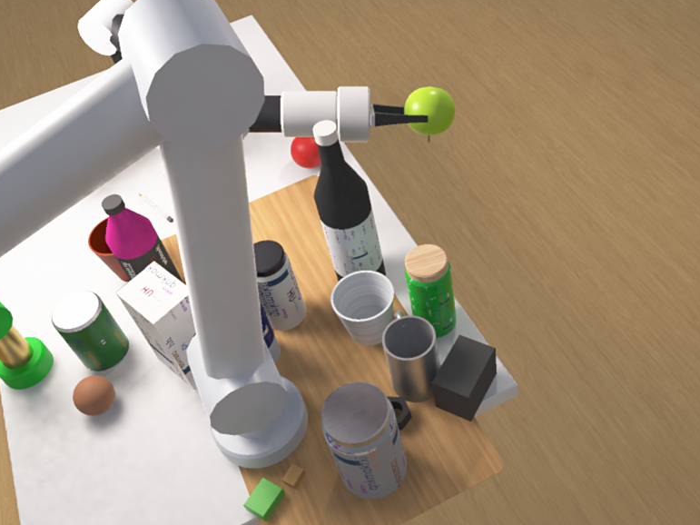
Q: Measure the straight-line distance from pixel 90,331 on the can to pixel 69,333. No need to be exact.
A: As the crow flies, pixel 90,331 on the can to pixel 69,333 is 3 cm.
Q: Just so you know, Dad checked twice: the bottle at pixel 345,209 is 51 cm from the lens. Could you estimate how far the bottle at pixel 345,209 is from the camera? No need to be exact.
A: The bottle at pixel 345,209 is at a depth of 51 cm.
